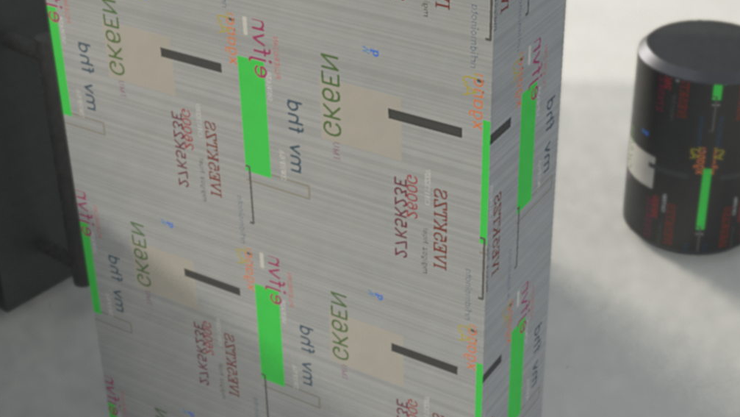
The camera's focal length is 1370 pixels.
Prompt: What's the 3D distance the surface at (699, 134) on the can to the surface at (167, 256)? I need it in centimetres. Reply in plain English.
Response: Between the surface at (699, 134) on the can and the surface at (167, 256), the distance is 30cm.

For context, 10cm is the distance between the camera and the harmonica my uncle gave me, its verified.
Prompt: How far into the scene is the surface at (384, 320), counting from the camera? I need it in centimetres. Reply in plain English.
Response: The surface at (384, 320) sits 50cm from the camera.

